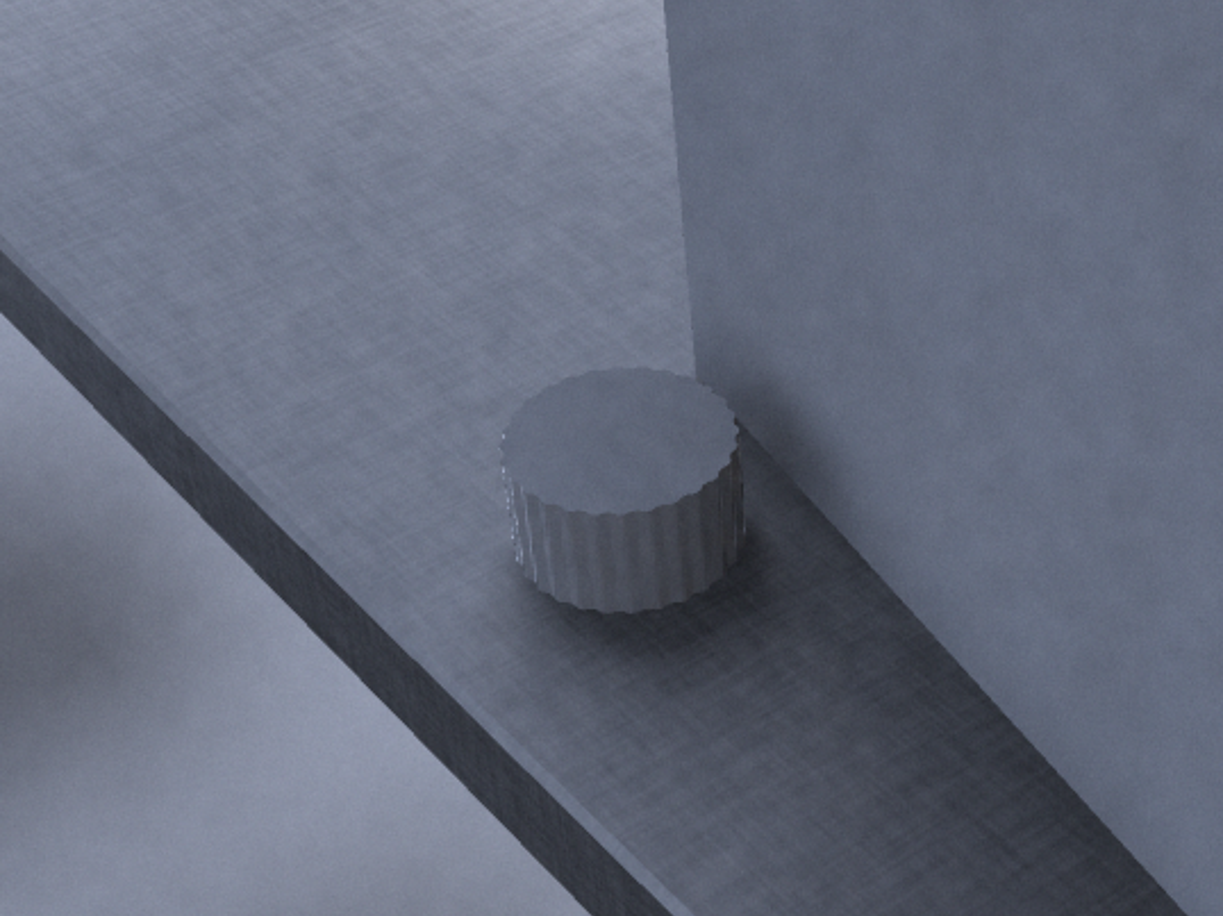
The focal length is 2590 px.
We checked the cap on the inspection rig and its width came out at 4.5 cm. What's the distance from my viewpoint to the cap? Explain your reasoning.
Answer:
Real span = 4.5 cm (given)
Edges: (510, 507), (740, 472)
Span in pixels = √((740 - 510)² + (507 - 472)²) = 233 px
Depth = focal length · real span / span in pixels = 2590 · 4.5 / 233 = 50.0 cm
